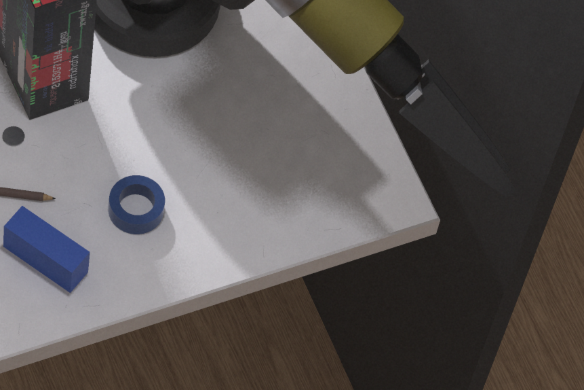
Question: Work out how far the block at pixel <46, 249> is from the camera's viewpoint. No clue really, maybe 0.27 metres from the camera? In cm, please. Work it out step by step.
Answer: True size ≈ 8.3 cm
Edges: (7, 222), (84, 275)
Size in the image = √((84 - 7)² + (275 - 222)²) = 93 px
Focal length ≈ 2750 px
Depth = focal length × true size / size in the image = 2750 × 8.3 / 93 = 245.4 cm
